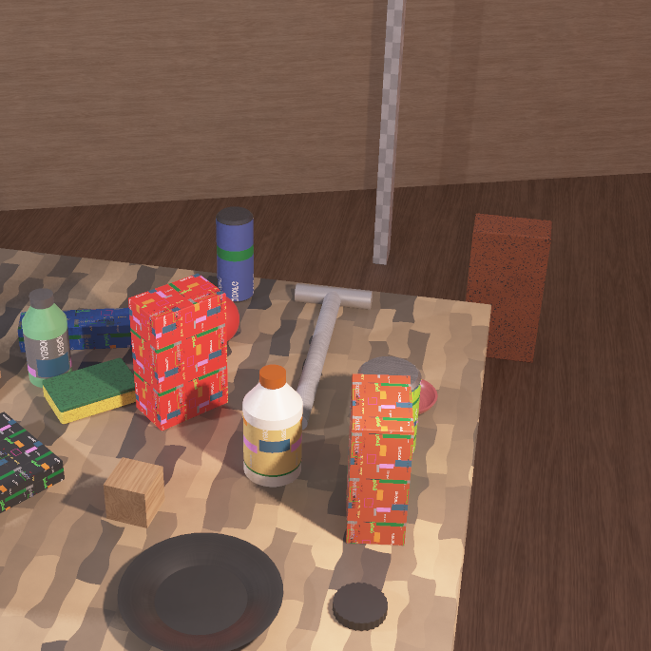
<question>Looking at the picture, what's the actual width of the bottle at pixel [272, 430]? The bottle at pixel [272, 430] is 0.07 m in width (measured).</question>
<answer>0.07 m</answer>
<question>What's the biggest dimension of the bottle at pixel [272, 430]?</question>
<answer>~0.16 m</answer>
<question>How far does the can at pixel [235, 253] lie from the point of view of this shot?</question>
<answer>~1.73 m</answer>
